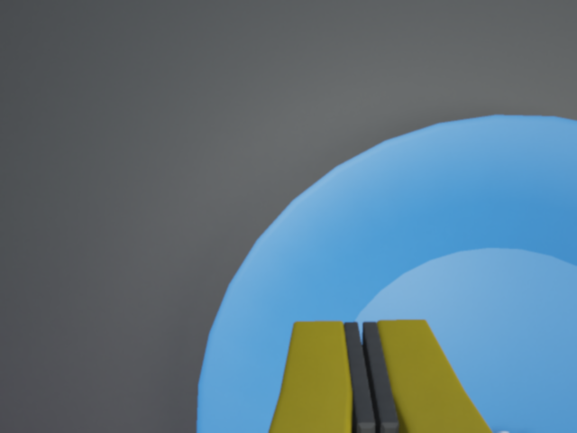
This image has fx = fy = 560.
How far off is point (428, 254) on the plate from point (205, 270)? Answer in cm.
10 centimetres
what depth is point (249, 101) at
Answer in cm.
25.5 centimetres
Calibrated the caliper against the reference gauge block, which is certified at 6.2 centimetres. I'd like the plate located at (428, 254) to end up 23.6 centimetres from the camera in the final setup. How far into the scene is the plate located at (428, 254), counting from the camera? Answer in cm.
24.4 centimetres
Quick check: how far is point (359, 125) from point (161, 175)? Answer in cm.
9.3 centimetres
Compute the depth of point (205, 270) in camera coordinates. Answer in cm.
25.9 centimetres
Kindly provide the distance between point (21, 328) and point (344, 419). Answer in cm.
23.6 centimetres
